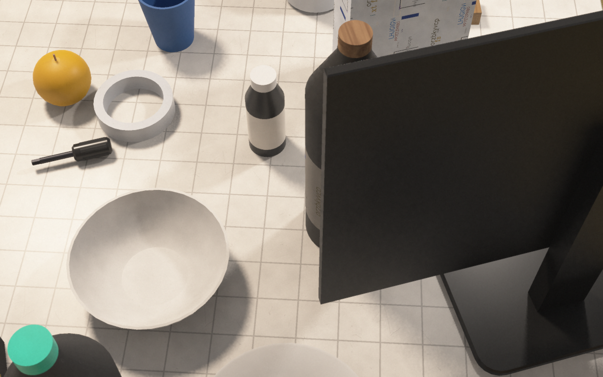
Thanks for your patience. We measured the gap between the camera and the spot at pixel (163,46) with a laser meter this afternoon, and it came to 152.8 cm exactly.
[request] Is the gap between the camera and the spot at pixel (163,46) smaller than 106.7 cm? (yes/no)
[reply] No.
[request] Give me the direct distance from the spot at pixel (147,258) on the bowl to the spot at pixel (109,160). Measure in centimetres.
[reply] 20.9 cm.
